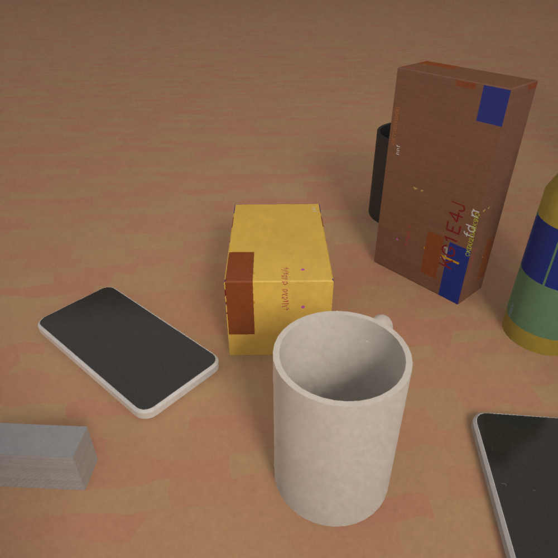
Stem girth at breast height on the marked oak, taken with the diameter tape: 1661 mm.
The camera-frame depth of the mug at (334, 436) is 221 mm.
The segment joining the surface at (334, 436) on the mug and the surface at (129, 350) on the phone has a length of 195 mm.
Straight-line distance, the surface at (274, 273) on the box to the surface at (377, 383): 107 mm.
